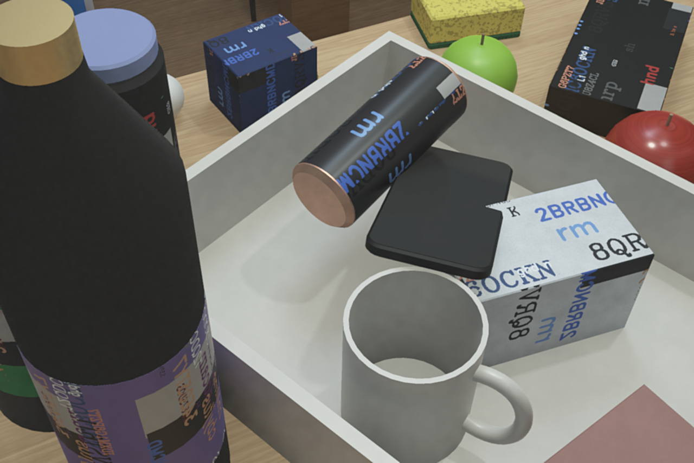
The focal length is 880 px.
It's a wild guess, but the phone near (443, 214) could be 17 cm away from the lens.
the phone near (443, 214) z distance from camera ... 55.1 cm
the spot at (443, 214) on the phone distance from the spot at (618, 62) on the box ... 28.9 cm
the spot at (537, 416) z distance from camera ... 55.1 cm
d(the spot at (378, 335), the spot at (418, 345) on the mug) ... 3 cm
